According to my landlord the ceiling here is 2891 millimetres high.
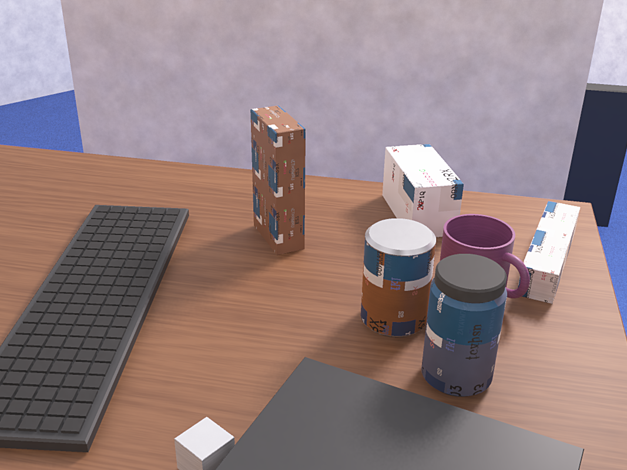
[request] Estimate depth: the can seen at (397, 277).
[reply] 763 millimetres
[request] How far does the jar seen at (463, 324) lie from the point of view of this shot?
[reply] 678 millimetres
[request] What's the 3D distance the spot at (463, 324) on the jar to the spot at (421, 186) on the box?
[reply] 308 millimetres
